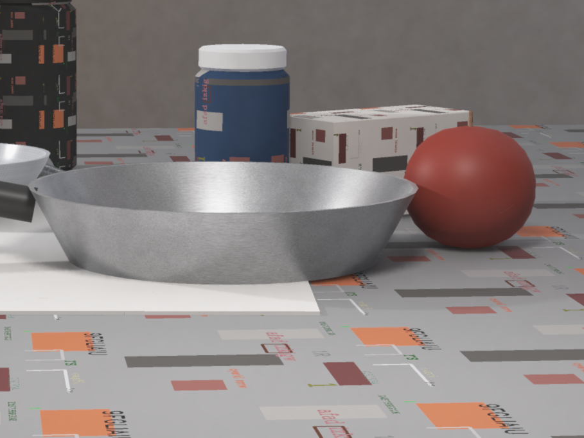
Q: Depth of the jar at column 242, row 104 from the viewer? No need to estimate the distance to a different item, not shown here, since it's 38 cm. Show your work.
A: Real size ≈ 6.5 cm
Endpoints: (194, 103), (289, 103)
Apparent size = 289 − 194 = 95 px
Focal length ≈ 2070 px
Depth = focal length × real size ÷ apparent size = 2070 × 6.5 ÷ 95 = 141.6 cm
